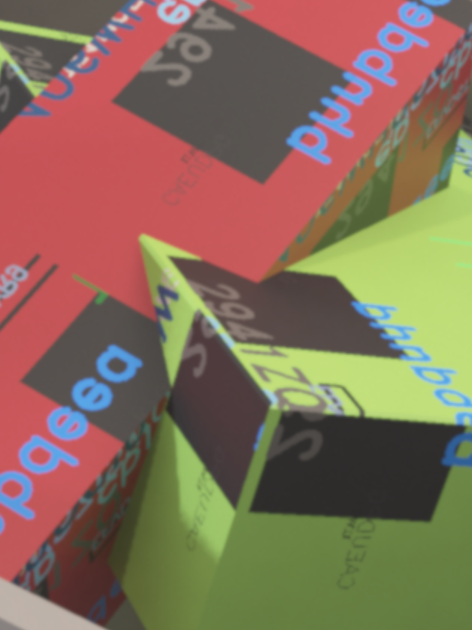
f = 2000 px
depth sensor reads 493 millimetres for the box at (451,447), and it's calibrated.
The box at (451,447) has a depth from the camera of 493 millimetres.
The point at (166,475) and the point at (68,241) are 72 millimetres apart.
